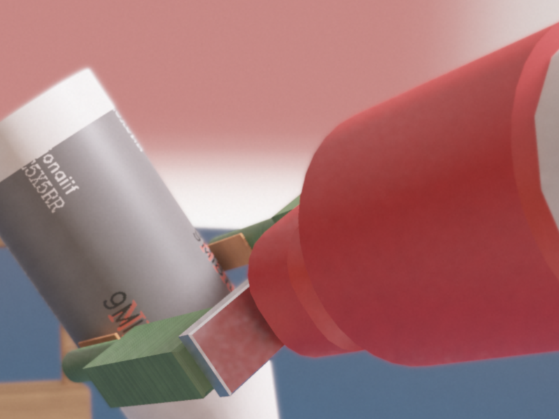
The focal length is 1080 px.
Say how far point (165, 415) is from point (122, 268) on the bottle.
0.05m

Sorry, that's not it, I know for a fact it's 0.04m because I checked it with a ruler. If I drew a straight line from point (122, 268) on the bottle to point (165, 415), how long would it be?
0.04m

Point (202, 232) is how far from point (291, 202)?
3.12m

